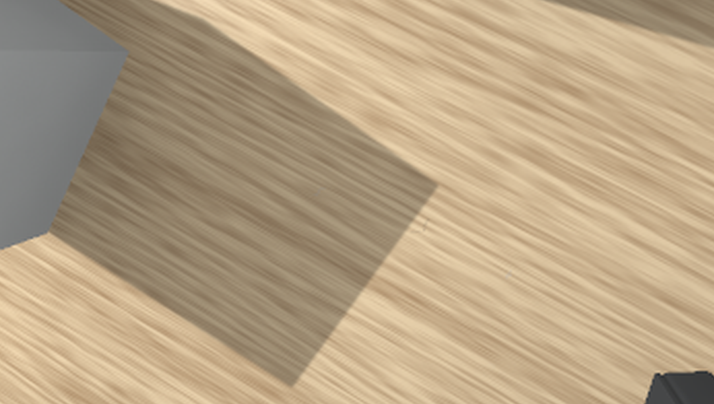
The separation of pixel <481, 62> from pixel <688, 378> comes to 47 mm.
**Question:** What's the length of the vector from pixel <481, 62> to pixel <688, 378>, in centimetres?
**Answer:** 4.7

